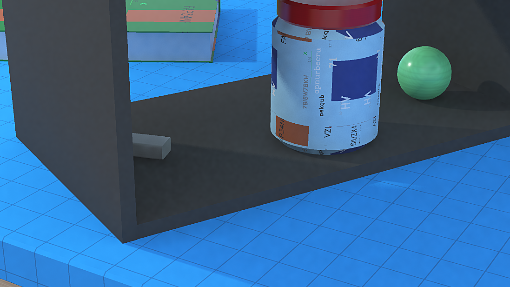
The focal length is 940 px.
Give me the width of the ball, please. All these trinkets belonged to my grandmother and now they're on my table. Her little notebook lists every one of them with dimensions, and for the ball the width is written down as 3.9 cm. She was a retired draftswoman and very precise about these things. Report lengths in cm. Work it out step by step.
True size ~ 3.9 cm (your figure)
So the width is 3.9 cm.
